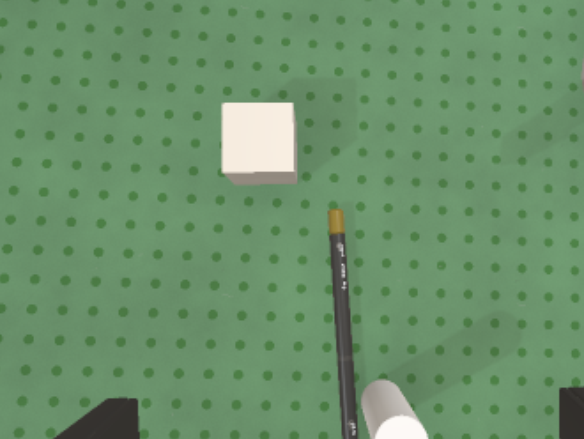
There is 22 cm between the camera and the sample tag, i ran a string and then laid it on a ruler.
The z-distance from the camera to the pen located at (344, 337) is 24 cm.
